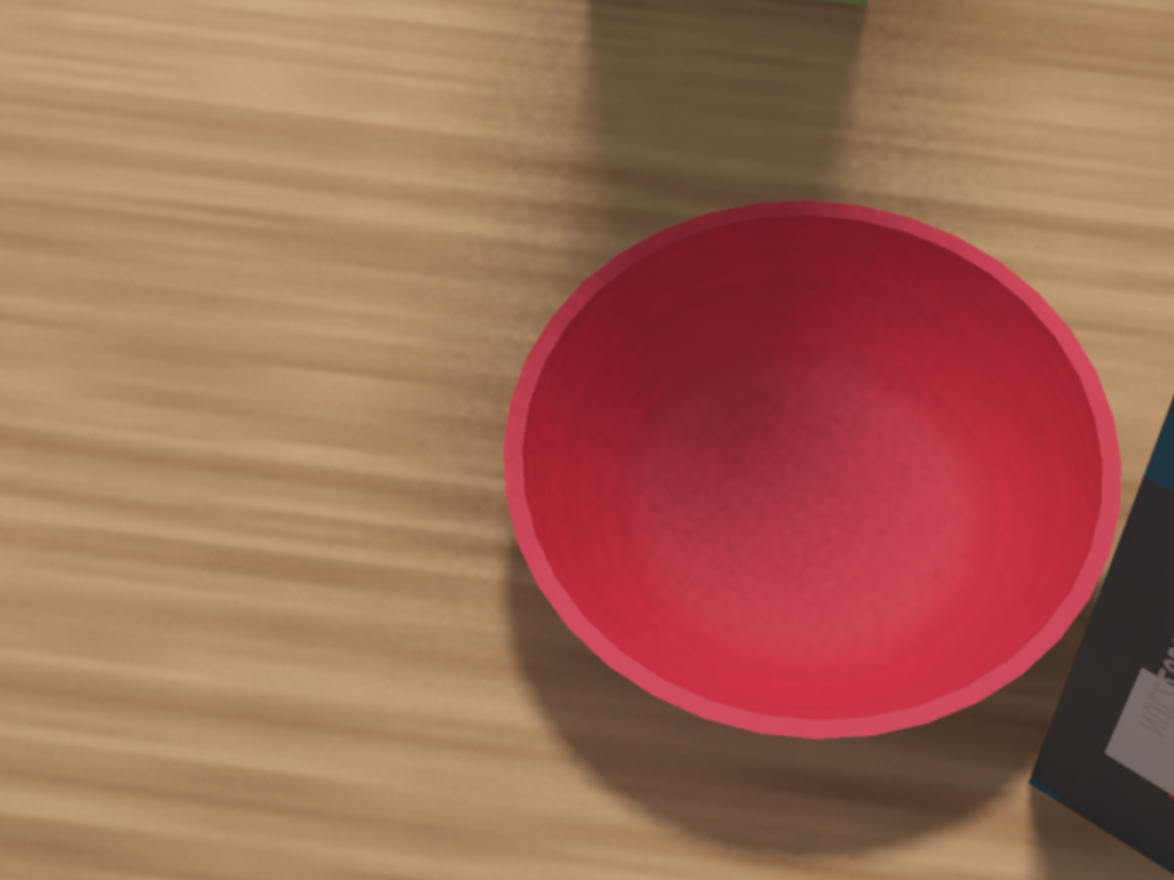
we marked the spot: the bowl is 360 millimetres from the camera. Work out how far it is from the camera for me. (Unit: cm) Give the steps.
Depth = 36.0 cm (your figure)
So the depth is 36.0 cm.
